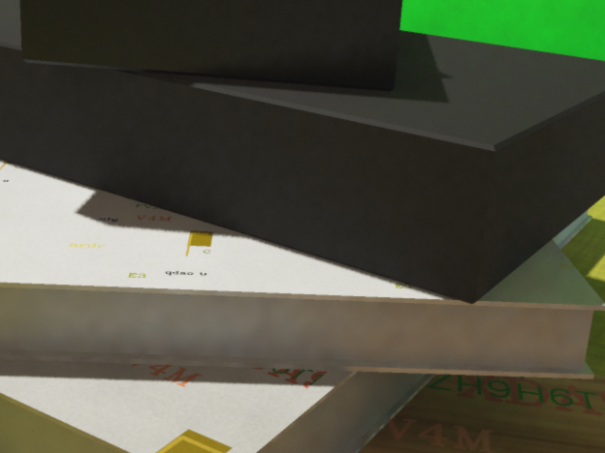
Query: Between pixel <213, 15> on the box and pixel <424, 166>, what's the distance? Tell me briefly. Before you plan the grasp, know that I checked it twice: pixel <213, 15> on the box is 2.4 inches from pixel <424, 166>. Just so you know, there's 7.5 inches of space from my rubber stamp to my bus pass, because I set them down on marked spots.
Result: Based on your figure, 2.4 inches.
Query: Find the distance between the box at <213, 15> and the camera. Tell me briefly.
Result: 7.7 inches.
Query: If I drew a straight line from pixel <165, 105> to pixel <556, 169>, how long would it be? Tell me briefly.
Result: 3.4 inches
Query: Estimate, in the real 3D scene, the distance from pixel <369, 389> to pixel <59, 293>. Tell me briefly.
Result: I get 2.6 inches.
